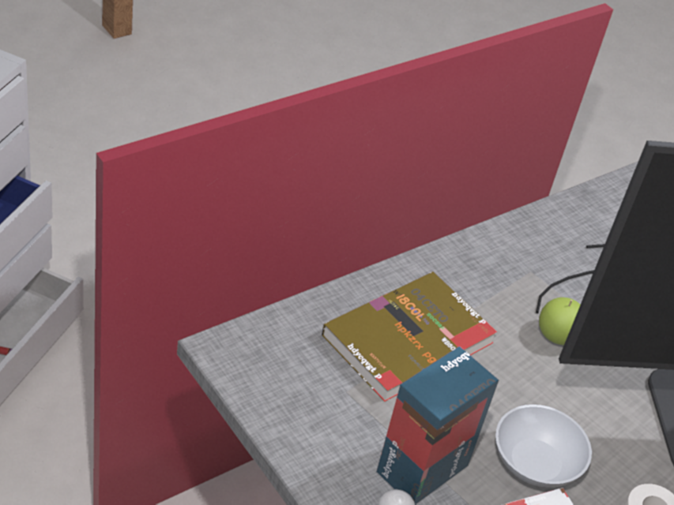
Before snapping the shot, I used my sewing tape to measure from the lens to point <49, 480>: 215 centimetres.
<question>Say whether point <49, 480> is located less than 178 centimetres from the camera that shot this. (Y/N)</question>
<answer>N.</answer>
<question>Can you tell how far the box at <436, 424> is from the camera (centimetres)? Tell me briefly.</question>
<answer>130 centimetres from the camera.</answer>
